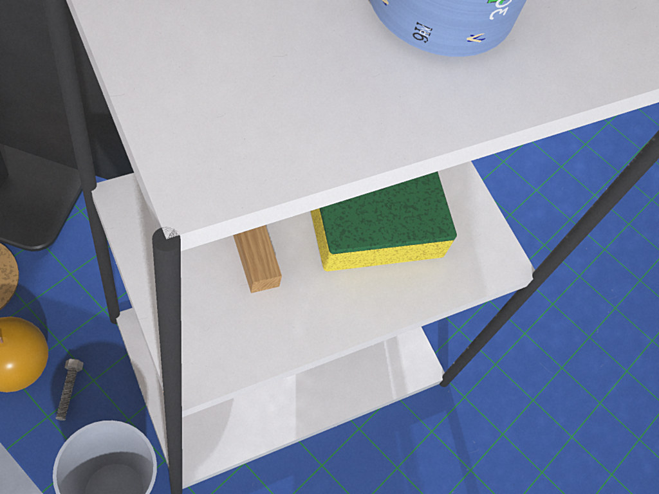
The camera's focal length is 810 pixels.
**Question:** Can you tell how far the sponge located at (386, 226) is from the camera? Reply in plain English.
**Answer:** Somewhere near 625 millimetres.

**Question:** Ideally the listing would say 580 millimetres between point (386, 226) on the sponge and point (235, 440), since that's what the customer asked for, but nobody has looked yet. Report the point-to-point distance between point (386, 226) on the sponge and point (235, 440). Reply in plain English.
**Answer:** Roughly 332 millimetres in a straight line.

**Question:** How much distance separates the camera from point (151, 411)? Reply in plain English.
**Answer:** Its depth is about 834 millimetres.

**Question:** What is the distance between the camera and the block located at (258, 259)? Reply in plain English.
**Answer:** The depth is 614 millimetres.

